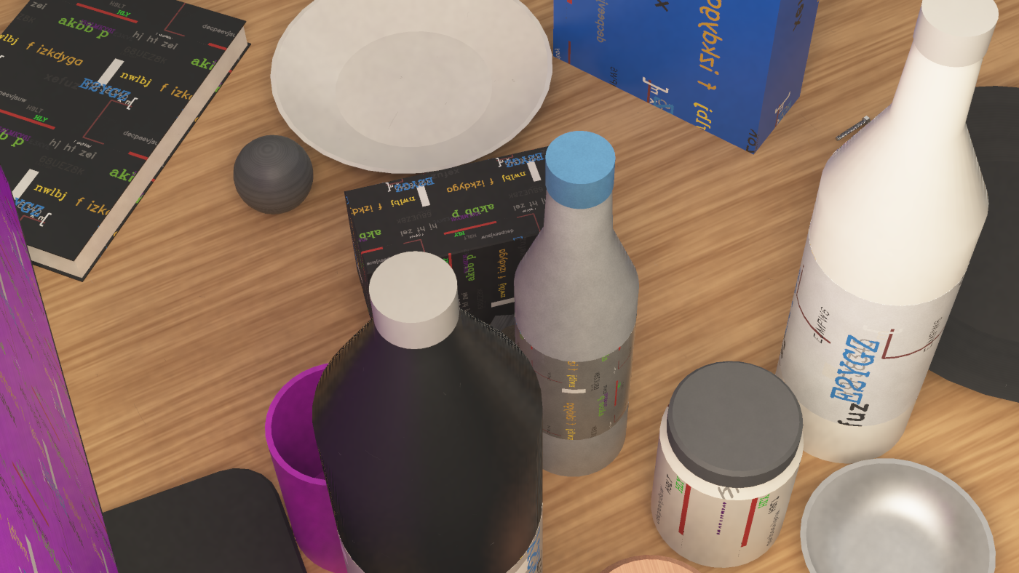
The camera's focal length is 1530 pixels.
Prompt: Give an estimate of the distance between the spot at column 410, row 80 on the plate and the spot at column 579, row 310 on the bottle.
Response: about 33.6 centimeters

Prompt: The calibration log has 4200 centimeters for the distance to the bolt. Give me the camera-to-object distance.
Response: That 4200 centimeters doesn't fit this picture. I'd estimate 96.3 centimeters.

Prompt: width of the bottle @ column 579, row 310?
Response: about 5.8 centimeters

